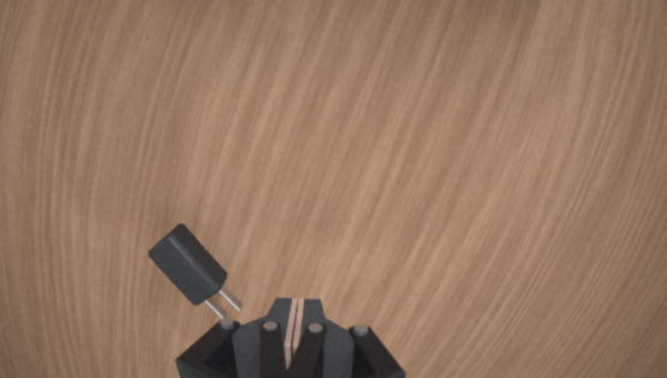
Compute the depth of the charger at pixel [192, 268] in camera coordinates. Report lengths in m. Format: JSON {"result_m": 0.167}
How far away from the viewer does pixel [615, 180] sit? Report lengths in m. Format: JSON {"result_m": 0.179}
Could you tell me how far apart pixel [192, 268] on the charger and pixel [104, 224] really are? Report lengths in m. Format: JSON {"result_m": 0.074}
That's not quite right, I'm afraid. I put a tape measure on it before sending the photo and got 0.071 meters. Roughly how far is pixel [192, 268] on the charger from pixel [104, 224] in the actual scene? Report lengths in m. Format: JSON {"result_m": 0.071}
